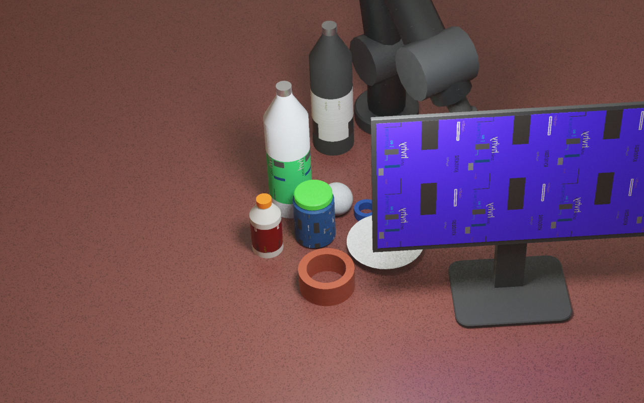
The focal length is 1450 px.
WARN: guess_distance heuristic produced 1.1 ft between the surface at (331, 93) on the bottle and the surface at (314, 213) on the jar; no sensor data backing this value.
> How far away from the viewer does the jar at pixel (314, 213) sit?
roughly 9.2 ft
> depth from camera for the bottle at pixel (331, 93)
roughly 9.7 ft
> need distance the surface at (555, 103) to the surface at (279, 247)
roughly 2.4 ft
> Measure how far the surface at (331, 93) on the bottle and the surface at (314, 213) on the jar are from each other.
roughly 0.9 ft
